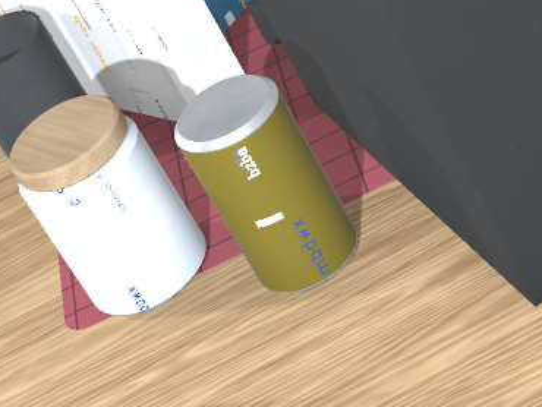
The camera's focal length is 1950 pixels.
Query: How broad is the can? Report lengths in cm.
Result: 6.4 cm
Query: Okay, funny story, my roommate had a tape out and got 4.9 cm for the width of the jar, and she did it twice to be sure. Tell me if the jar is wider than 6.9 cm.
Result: no
